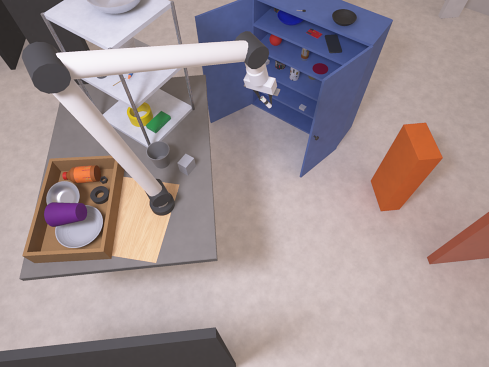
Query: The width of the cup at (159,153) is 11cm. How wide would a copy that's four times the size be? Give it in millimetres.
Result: 440 mm
